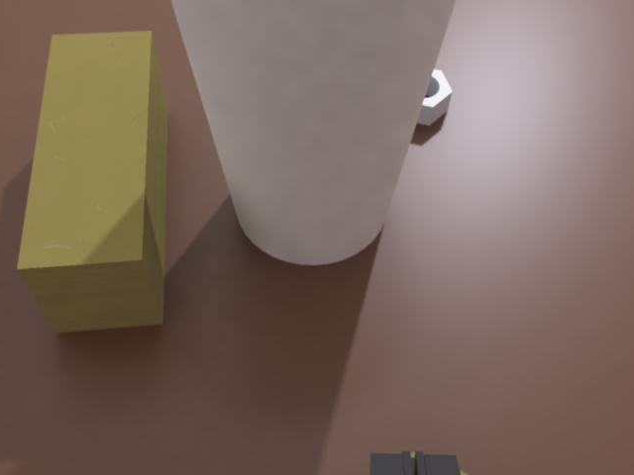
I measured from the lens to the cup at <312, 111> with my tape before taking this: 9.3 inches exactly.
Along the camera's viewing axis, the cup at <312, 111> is 9.3 inches out.
